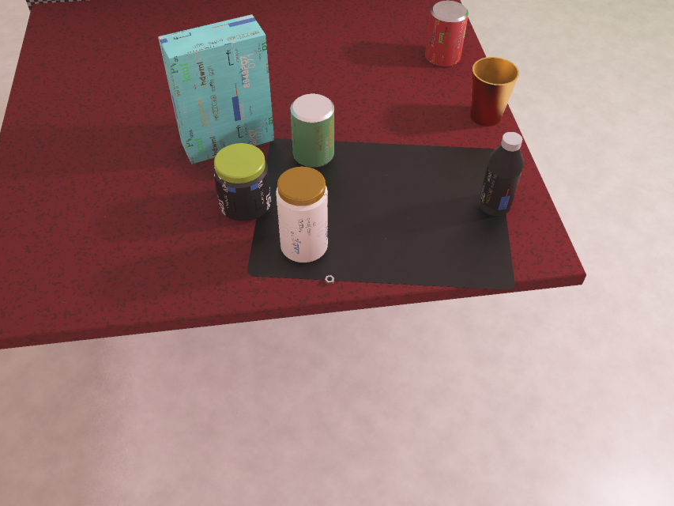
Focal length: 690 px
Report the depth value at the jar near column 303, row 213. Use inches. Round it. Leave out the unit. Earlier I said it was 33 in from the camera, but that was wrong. 39
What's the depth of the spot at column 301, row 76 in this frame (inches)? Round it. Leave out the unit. 55
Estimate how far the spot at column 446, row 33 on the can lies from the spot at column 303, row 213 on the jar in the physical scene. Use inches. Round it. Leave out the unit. 23
